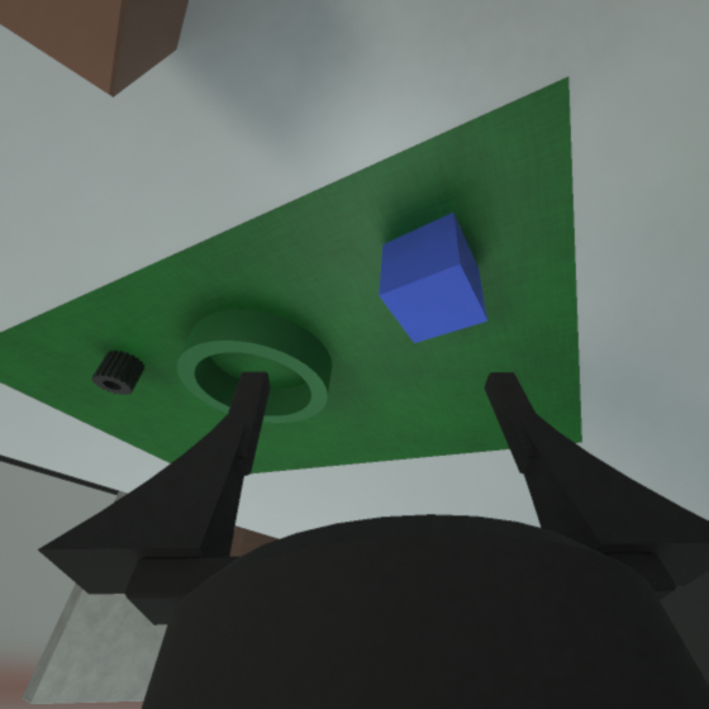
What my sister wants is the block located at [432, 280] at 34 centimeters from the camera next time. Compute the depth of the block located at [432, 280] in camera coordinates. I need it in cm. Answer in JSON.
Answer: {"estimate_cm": 14.3}
